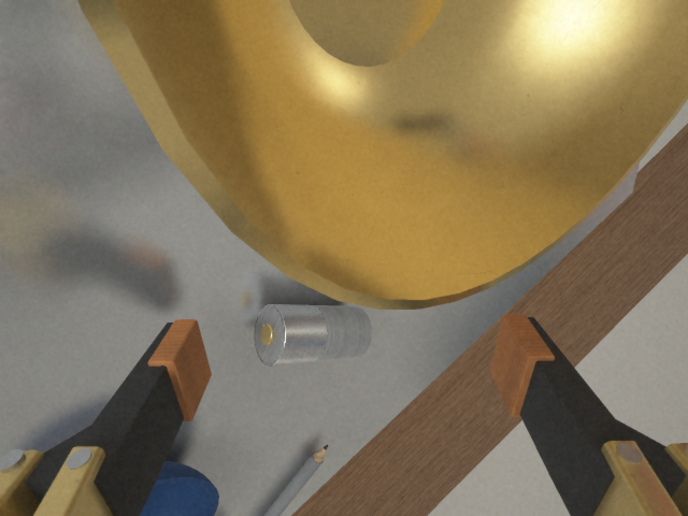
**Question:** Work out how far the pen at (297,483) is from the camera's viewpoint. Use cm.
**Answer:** I'd say 26 cm.

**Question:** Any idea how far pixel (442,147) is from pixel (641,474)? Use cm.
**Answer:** Roughly 11 cm.

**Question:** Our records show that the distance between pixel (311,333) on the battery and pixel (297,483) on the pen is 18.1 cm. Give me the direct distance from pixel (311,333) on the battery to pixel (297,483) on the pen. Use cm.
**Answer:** It comes to 18.1 cm.

